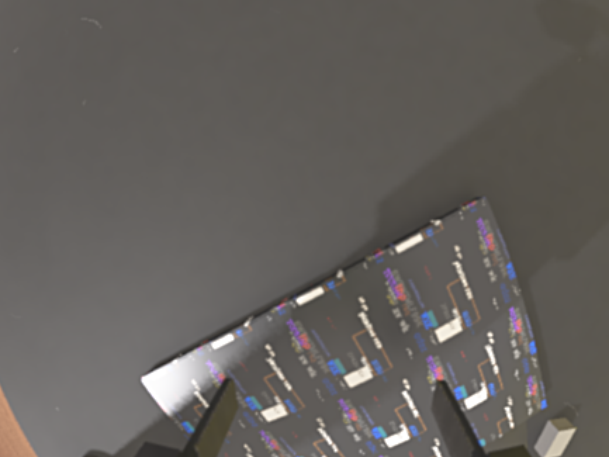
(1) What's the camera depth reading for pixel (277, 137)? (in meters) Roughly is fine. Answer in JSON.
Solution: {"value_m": 0.15}
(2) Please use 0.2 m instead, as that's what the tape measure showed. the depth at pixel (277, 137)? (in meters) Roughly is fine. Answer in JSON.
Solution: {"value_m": 0.2}
